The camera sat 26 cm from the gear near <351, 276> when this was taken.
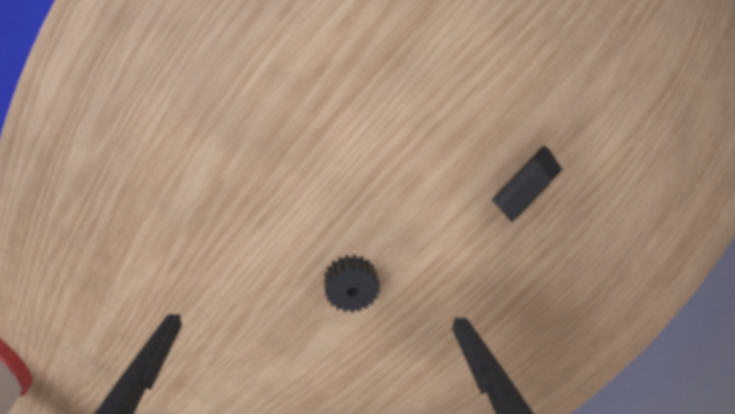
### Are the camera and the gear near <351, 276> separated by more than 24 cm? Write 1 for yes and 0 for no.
1

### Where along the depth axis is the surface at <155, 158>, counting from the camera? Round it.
22 cm

